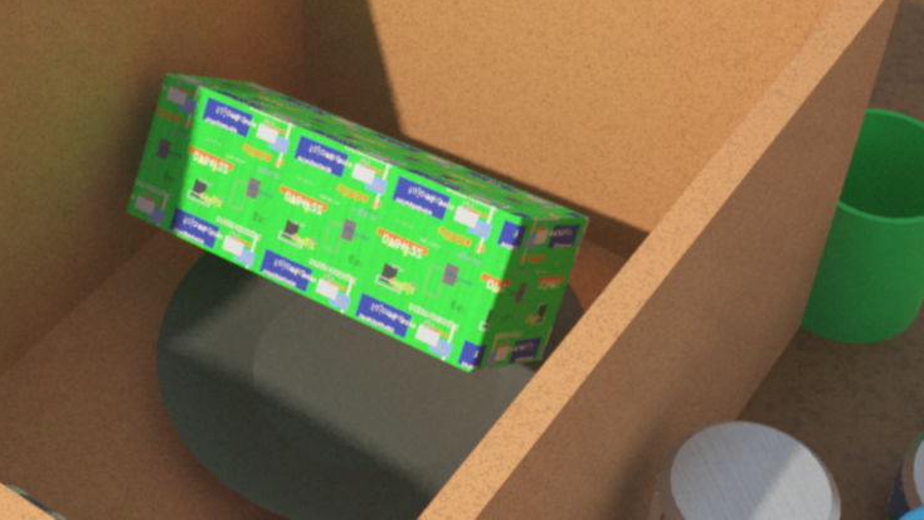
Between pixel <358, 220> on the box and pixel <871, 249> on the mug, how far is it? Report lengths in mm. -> 238mm
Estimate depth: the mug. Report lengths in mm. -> 800mm
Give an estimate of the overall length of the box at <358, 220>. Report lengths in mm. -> 200mm
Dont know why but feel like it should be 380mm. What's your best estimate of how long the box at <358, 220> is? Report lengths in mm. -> 200mm
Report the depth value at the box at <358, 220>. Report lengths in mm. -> 745mm
